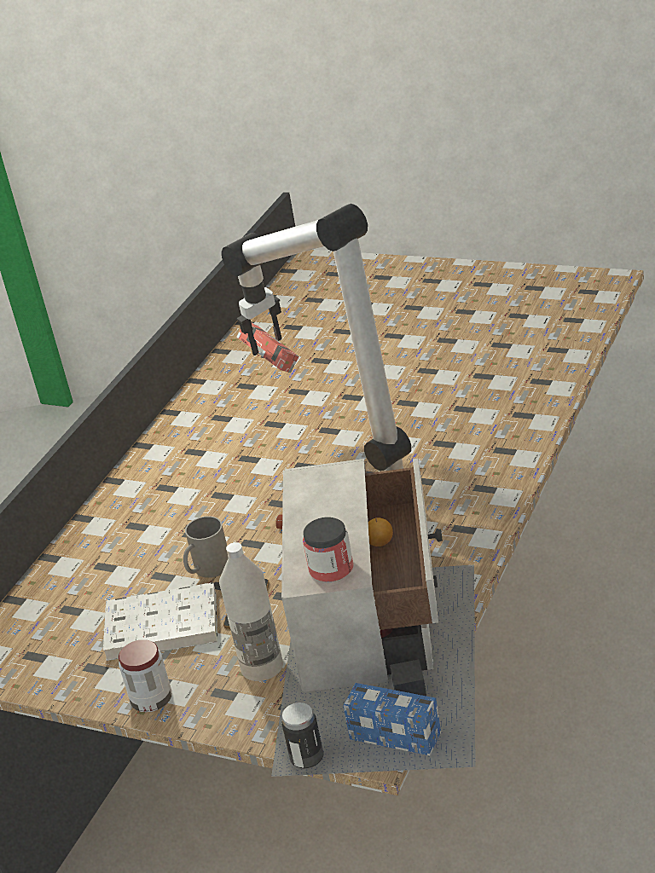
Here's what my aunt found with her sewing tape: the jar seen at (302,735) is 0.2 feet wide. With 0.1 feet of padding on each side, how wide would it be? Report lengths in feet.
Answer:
0.4 feet
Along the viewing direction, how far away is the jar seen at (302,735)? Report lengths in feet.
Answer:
roughly 8.8 feet
